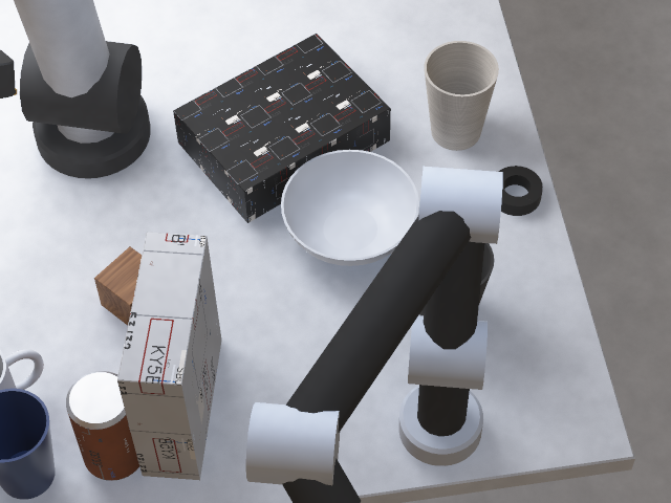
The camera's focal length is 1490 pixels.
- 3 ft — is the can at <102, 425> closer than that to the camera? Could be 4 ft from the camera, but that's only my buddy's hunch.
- No
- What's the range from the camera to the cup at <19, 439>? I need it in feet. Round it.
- About 5 ft
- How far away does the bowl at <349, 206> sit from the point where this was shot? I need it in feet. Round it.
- About 6 ft
